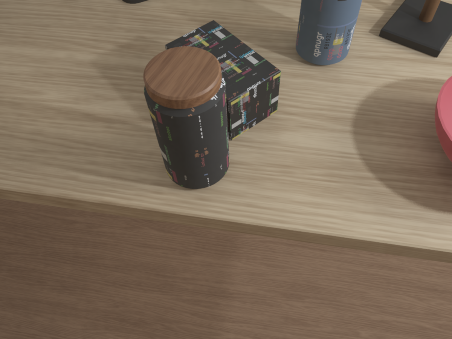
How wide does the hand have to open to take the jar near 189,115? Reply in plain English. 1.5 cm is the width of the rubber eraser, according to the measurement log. Width-wise, the jar near 189,115 comes in at 7.4 cm.
